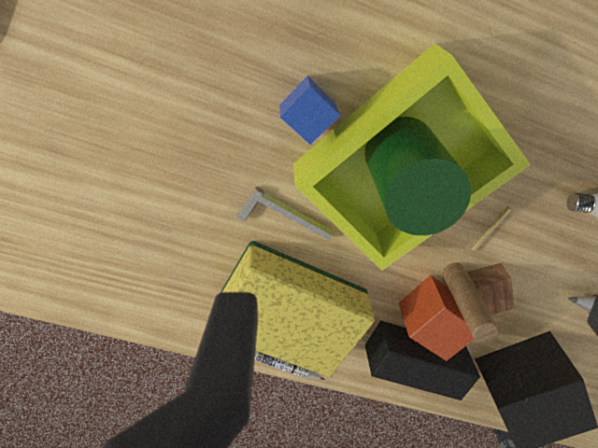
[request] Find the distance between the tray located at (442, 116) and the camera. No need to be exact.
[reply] 13 inches
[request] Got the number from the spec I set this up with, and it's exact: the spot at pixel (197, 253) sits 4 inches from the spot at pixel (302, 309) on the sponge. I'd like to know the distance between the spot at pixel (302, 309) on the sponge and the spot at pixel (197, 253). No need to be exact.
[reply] 4 inches
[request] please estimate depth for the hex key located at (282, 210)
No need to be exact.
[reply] 16 inches
